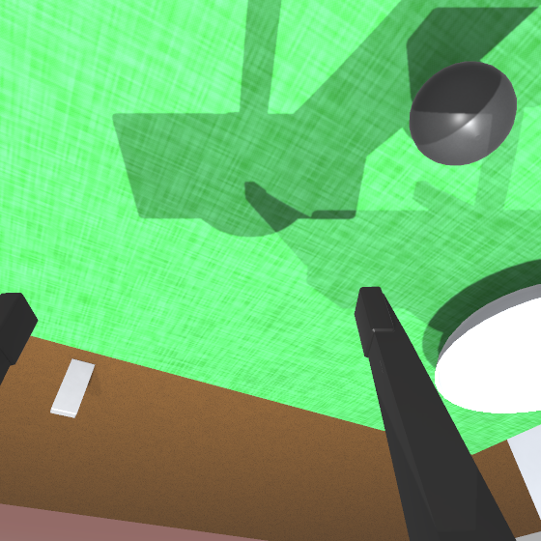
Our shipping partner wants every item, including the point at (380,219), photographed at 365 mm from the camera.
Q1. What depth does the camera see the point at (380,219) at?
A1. That's 275 mm.

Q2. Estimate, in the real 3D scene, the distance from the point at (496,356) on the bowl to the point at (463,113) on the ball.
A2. Somewhere around 286 mm.

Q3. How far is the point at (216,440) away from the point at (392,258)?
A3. My estimate is 2530 mm.

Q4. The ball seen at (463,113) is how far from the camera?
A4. Roughly 178 mm from the viewpoint.

